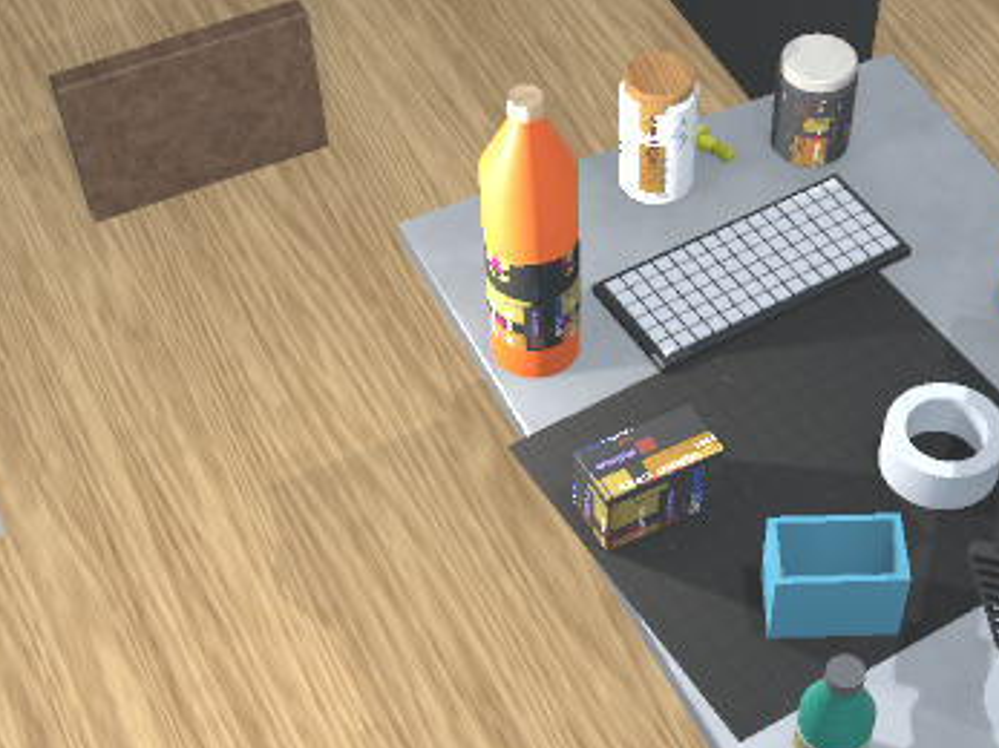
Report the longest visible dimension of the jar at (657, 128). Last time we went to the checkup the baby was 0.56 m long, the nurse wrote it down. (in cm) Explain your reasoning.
Distance from the camera ≈ 189.2 cm
Edges: (657, 53), (657, 202)
Apparent span = 202 − 53 = 149 px
Focal length ≈ 1870 px
Real span = distance from the camera × apparent span ÷ focal length = 189.2 × 149 ÷ 1870 = 15.1 cm
